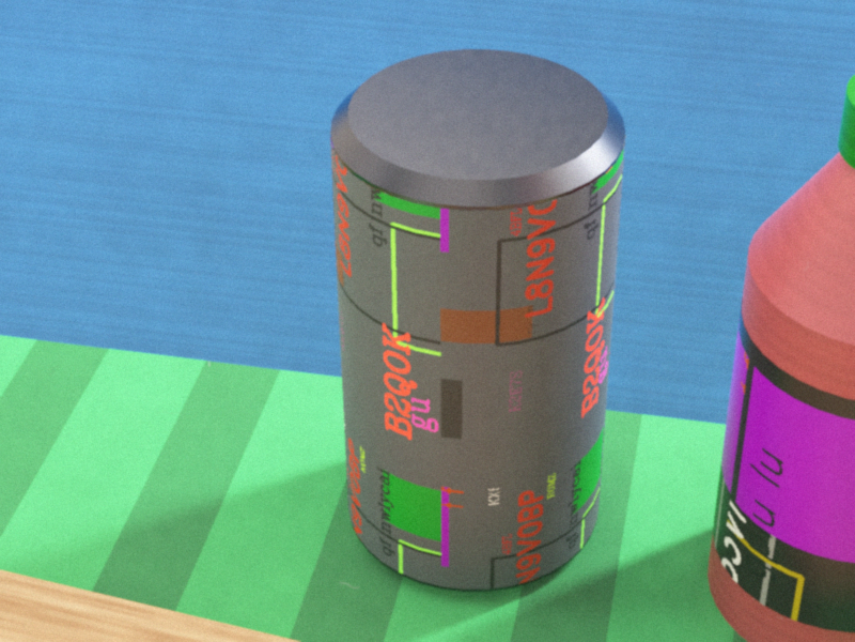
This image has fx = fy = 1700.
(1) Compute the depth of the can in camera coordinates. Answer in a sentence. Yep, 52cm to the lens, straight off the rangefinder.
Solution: The scene depth at the can is 52cm.
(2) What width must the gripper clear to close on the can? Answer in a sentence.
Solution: For the can, the width is 8.9cm.
